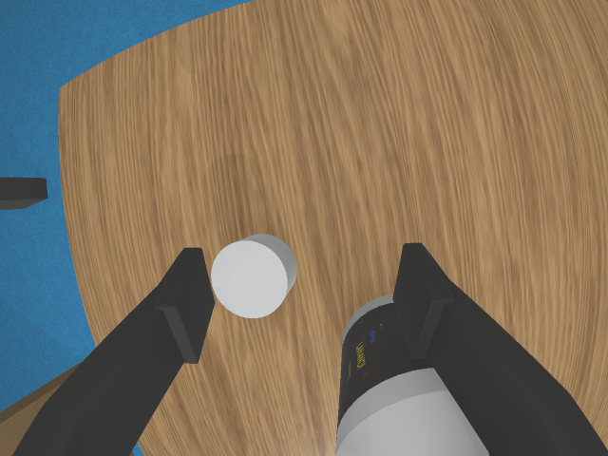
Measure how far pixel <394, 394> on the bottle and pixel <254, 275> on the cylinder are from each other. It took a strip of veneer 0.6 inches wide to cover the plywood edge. Estimated: 3.8 inches.
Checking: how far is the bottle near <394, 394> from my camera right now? It's 3.5 inches away.
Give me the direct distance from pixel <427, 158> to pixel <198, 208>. Roughly 5.8 inches in a straight line.
